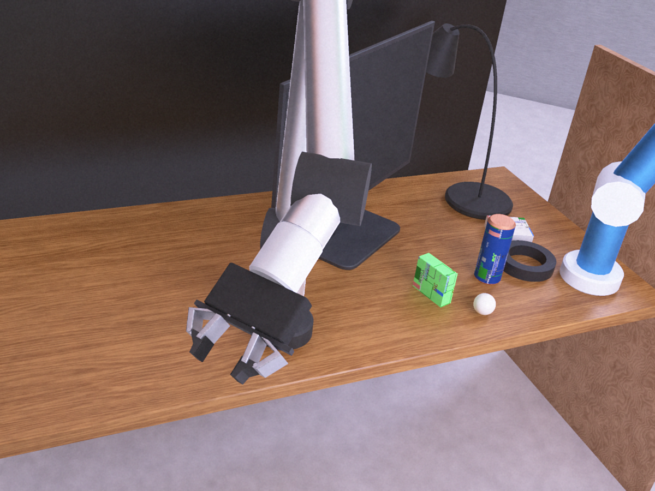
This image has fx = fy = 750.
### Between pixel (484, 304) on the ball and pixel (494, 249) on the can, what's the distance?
I'd say 121 mm.

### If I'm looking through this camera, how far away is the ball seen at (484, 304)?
The ball seen at (484, 304) sits about 1345 mm away.

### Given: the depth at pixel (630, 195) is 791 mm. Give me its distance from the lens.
From what you told me, 791 mm.

